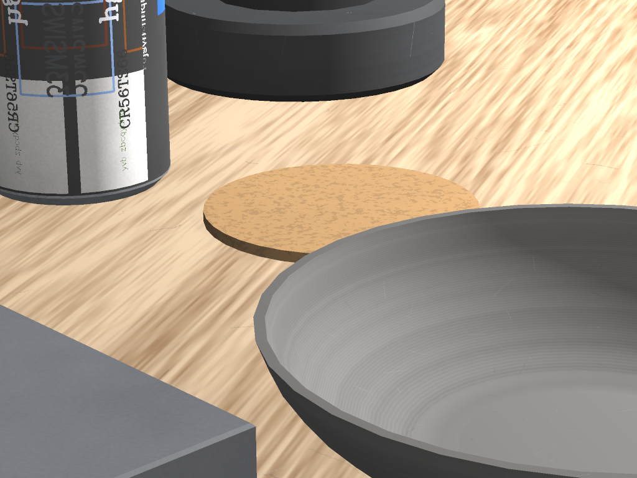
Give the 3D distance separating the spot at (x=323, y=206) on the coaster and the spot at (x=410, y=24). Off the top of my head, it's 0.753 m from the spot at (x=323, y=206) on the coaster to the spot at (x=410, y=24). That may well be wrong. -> 0.178 m
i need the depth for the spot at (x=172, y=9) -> 0.847 m
